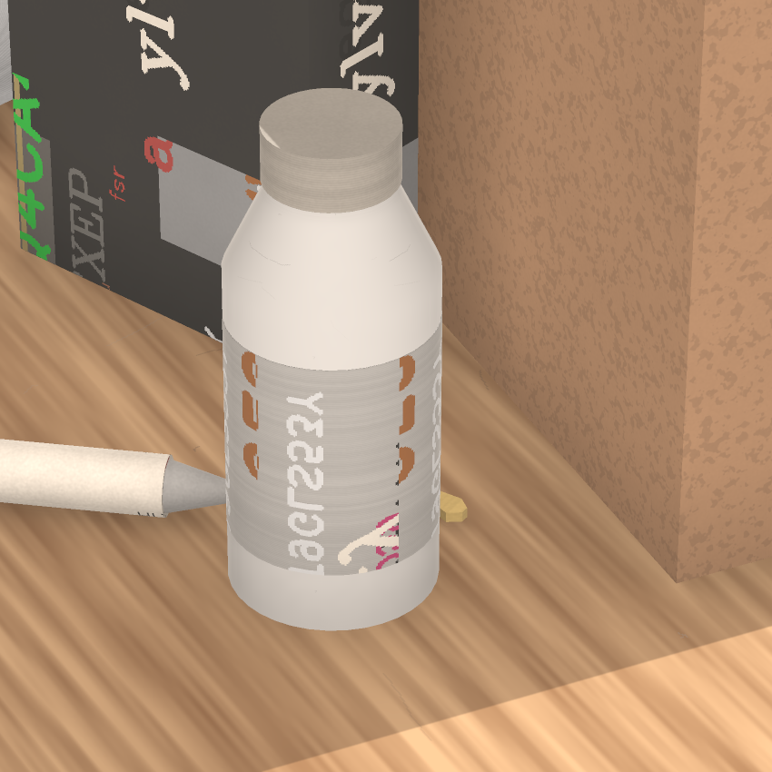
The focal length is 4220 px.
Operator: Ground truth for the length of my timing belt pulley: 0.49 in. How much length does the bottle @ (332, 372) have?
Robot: approx. 4.8 in
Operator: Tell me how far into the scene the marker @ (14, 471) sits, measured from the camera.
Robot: approx. 37.7 in
